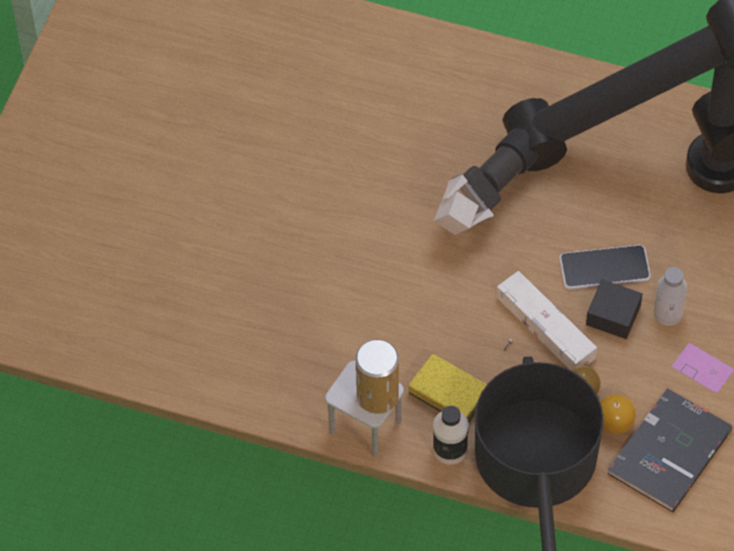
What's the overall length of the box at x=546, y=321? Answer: 0.2 meters
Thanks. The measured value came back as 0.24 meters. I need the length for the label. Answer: 0.24 meters
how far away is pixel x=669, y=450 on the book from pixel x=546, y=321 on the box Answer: 0.36 meters
